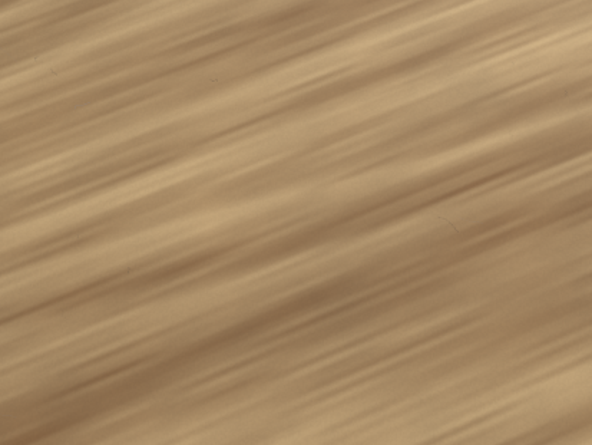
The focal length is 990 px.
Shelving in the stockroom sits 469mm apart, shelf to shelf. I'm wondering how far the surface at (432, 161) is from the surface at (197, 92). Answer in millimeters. 84
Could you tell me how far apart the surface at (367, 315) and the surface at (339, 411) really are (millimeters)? 31
